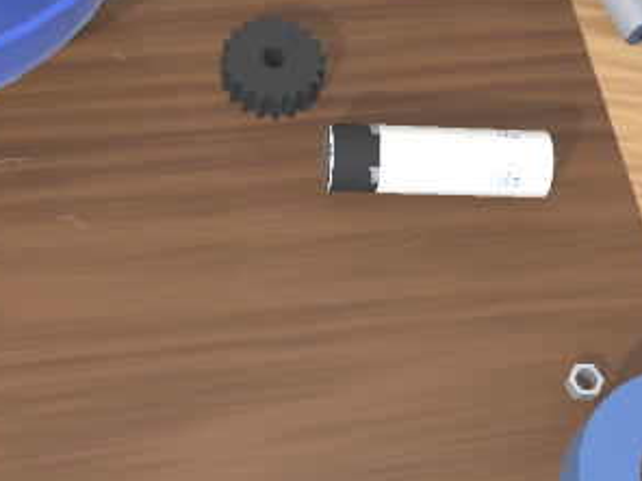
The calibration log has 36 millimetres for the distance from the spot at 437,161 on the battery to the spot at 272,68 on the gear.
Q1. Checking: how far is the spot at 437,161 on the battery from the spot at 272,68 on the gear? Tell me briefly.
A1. That's given as 36 millimetres.

